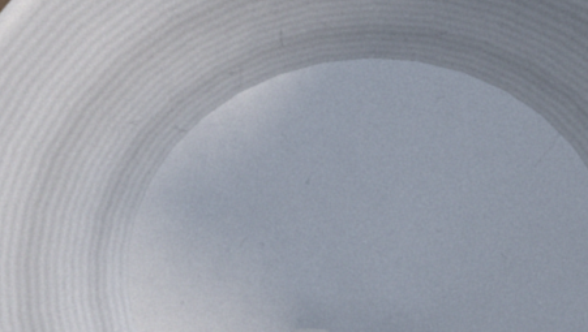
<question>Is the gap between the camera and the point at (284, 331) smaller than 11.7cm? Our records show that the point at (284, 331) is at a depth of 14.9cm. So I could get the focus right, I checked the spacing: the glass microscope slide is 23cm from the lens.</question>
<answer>No.</answer>
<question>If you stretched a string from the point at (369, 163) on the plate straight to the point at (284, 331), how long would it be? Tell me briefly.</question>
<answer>3.5cm</answer>
